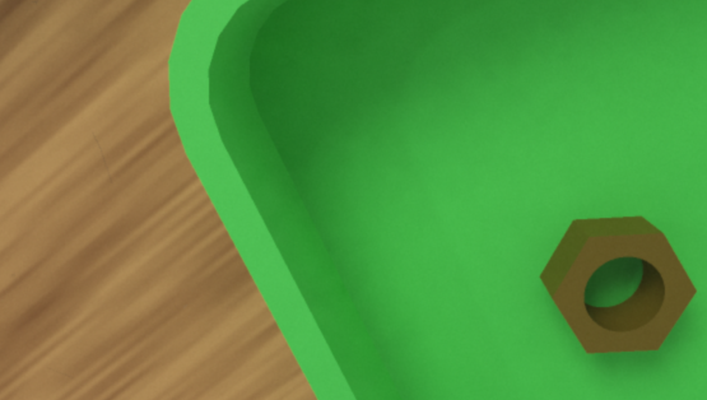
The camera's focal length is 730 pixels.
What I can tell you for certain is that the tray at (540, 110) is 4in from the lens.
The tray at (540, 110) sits 4in from the camera.
